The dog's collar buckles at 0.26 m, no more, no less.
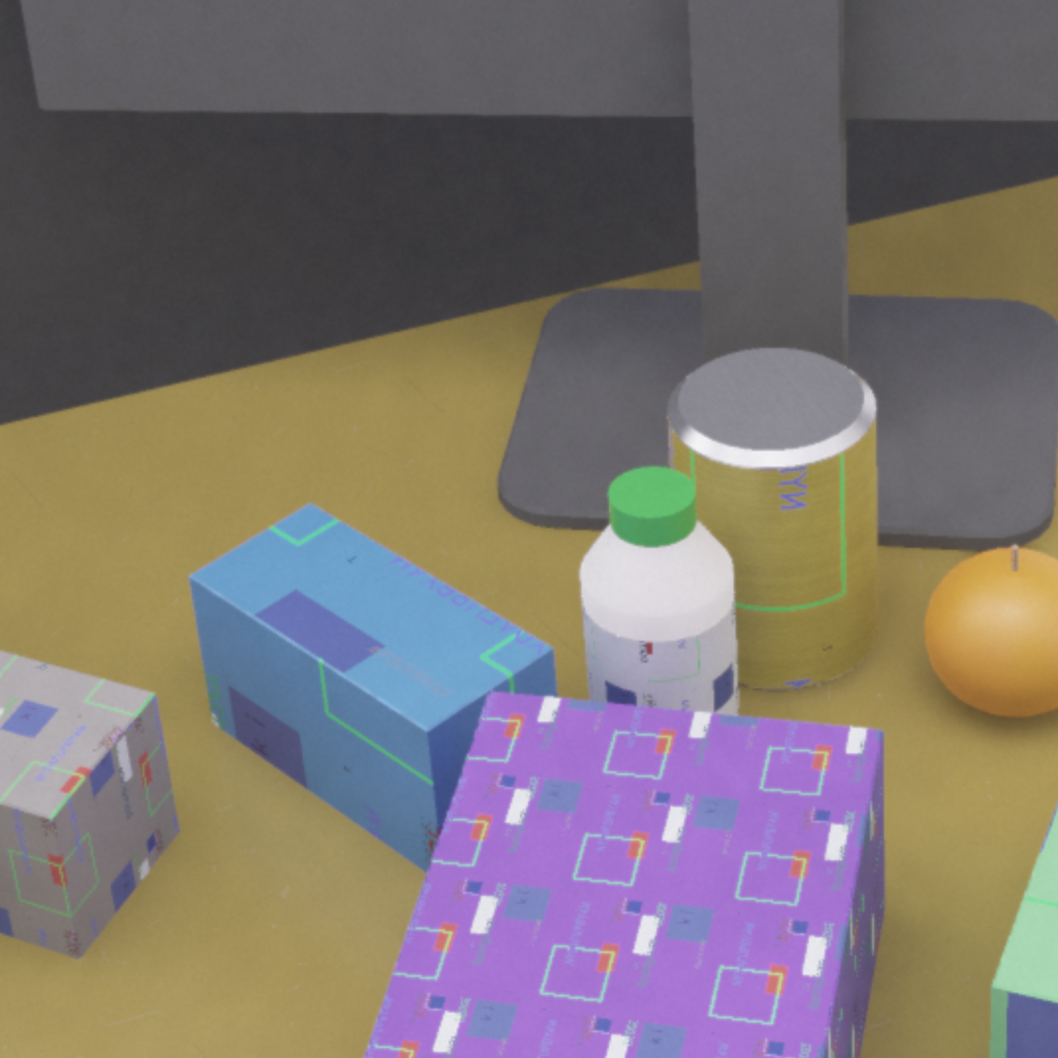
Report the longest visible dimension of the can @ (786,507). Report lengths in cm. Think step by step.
Distance ≈ 113.0 cm
Edge pixels: (770, 348), (775, 688)
Span in pixels = √((775 - 770)² + (688 - 348)²) = 340 px
Focal length ≈ 3060 px
Real span = distance · span in pixels / focal length = 113.0 · 340 / 3060 = 12.6 cm
